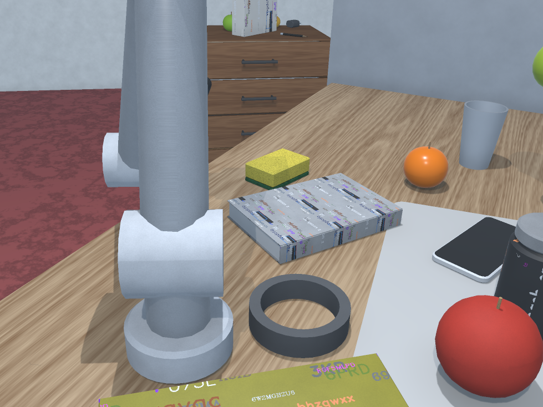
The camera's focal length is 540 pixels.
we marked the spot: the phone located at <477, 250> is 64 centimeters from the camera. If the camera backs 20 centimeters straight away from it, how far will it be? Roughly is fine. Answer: 84 centimeters
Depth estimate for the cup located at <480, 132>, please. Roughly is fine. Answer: around 85 centimeters
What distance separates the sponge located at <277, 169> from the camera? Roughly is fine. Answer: around 78 centimeters
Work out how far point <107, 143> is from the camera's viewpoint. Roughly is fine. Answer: around 69 centimeters
